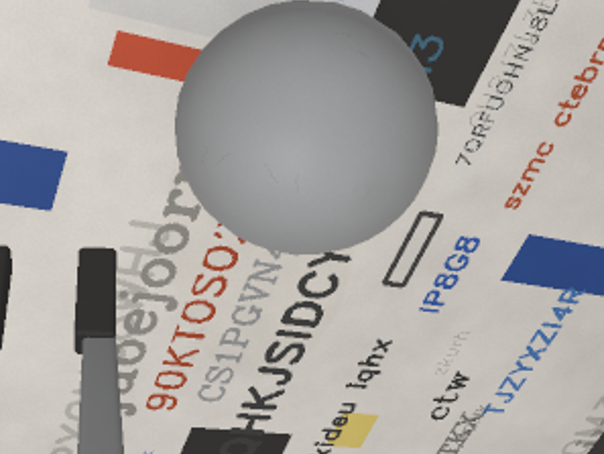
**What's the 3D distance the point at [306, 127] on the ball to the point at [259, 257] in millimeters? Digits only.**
104

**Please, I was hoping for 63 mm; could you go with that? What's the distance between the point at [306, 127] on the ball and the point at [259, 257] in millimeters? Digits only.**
104

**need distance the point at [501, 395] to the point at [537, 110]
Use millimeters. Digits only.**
140

